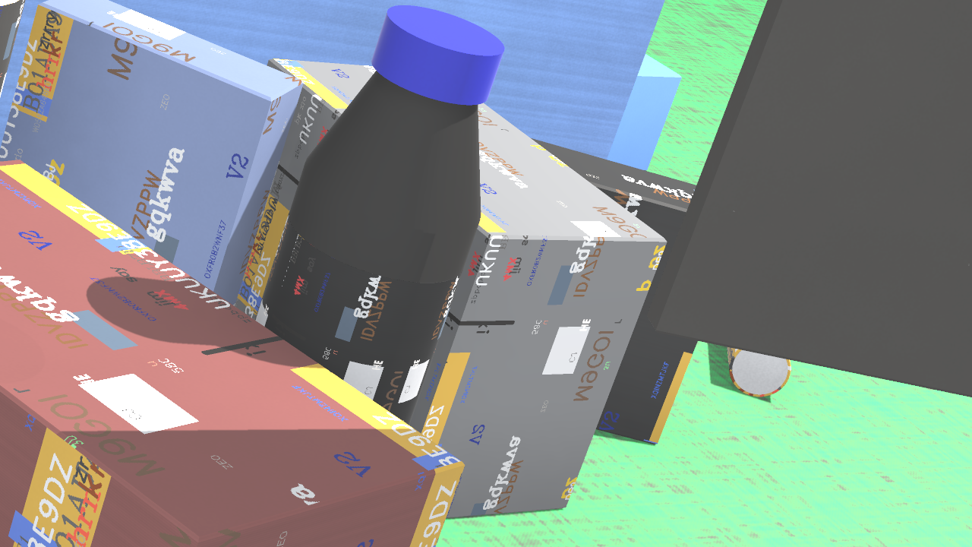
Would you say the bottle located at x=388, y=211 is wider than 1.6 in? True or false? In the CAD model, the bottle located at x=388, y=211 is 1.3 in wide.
false

